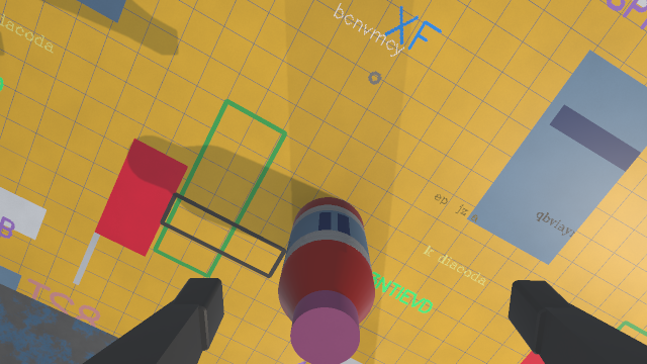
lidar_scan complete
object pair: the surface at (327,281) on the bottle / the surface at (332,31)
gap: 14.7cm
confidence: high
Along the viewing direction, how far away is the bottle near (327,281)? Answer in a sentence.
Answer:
Along the camera's viewing axis, the bottle near (327,281) is 18.6cm out.
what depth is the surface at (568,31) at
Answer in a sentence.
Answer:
The camera depth at the surface at (568,31) is 23.9cm.
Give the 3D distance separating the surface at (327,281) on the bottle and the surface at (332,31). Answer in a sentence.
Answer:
Taking depth into account, the surface at (327,281) on the bottle and the surface at (332,31) are 14.7cm apart.
